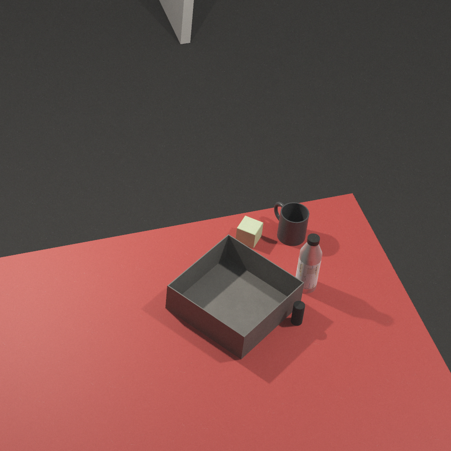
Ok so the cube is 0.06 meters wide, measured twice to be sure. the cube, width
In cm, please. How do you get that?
Physical size ≈ 6.0 cm, as given
So the width is 6.0 cm.
